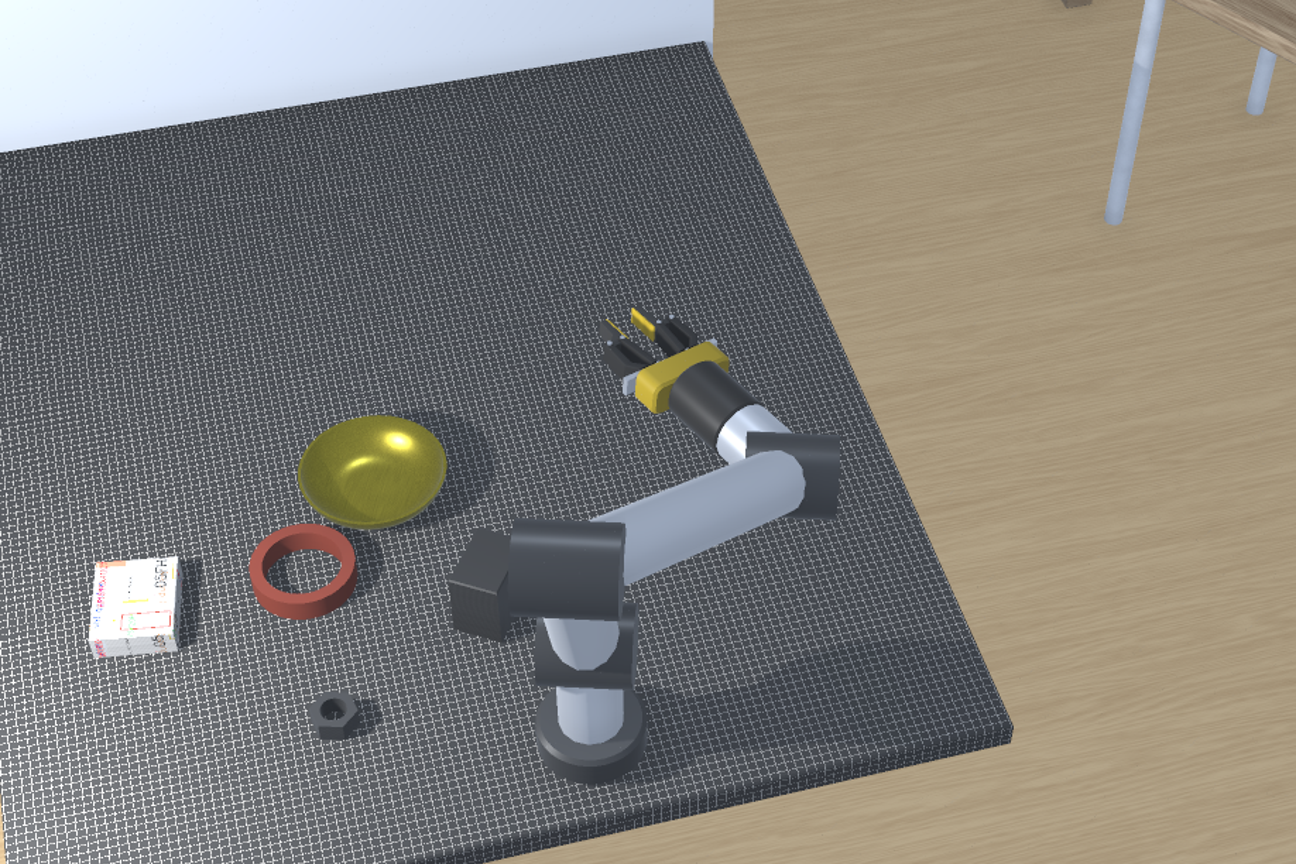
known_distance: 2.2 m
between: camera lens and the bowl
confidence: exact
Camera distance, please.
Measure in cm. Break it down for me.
Depth = 220.0 cm (as stated)
Answer: 220.0 cm
